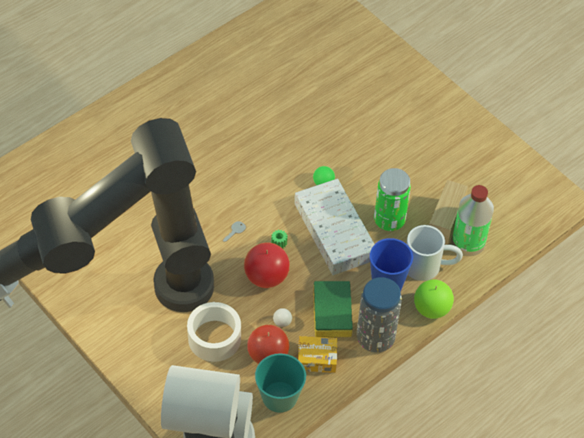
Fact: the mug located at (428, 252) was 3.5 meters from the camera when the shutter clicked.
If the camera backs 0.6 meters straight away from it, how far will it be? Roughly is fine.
4.1 meters

